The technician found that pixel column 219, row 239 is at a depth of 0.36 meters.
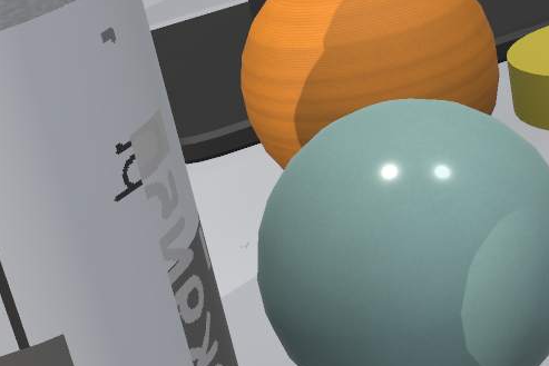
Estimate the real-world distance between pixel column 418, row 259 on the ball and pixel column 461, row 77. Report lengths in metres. 0.125
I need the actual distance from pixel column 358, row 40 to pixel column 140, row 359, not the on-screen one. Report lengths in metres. 0.167
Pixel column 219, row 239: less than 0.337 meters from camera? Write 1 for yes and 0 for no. 0
